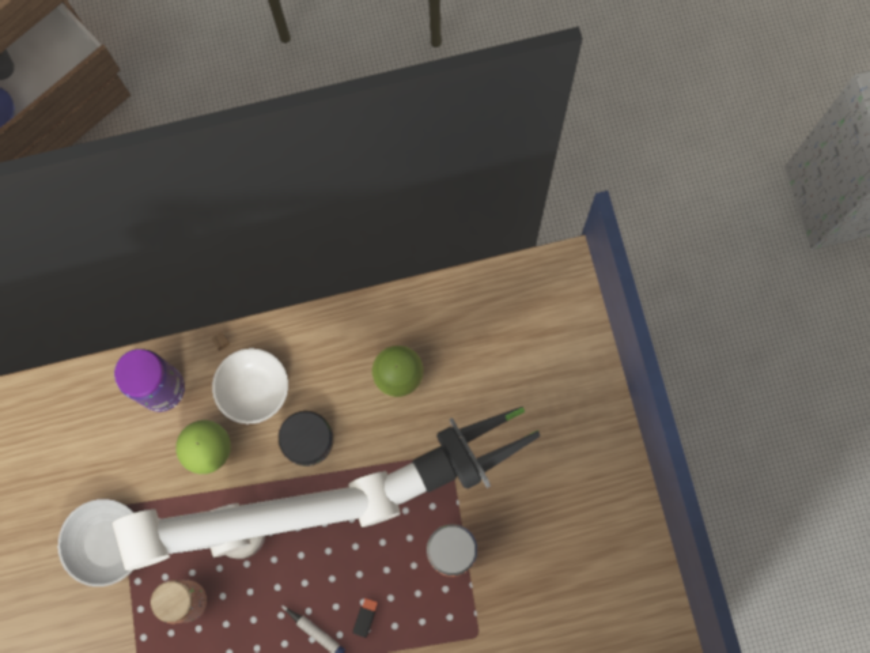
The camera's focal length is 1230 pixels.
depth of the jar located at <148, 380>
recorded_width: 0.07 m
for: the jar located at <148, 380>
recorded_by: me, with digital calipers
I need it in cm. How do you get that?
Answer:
Physical size = 7.0 cm, as given
Endpoints: (134, 400), (164, 361)
Size in pixels = √((164 − 134)² + (400 − 361)²) = 49 px
Distance = focal length × physical size / size in pixels = 1230 × 7.0 / 49 = 175.7 cm
